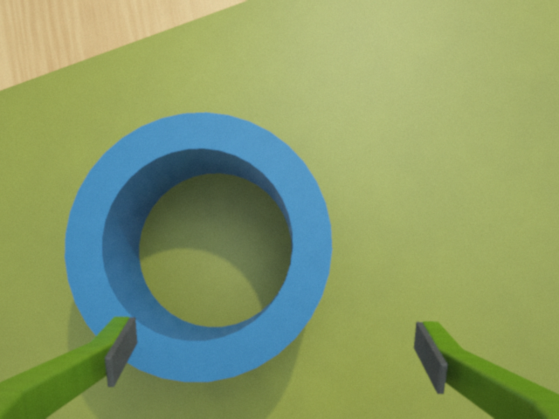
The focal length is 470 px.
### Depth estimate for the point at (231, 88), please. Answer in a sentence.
The distance between the lens and the point at (231, 88) is 243 mm.

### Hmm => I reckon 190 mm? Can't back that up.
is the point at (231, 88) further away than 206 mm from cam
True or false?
True

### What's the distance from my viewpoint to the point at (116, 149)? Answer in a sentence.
In camera coordinates, the point at (116, 149) has a depth of 190 mm.

